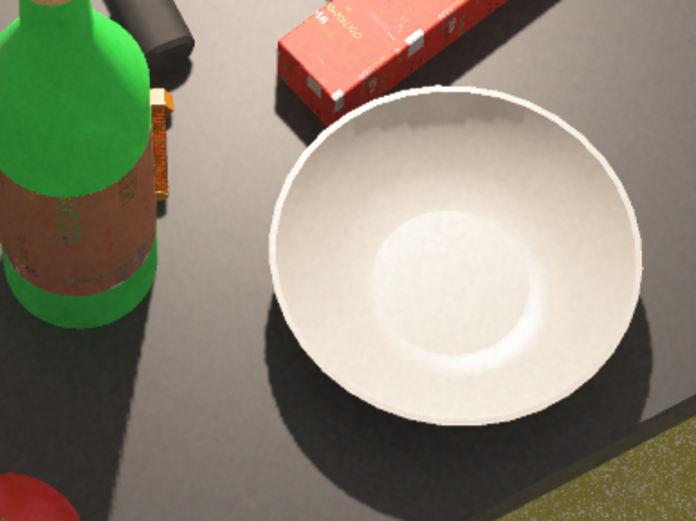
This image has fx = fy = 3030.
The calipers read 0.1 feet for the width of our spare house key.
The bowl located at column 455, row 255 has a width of 0.6 feet.
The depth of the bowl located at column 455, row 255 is 4.9 feet.
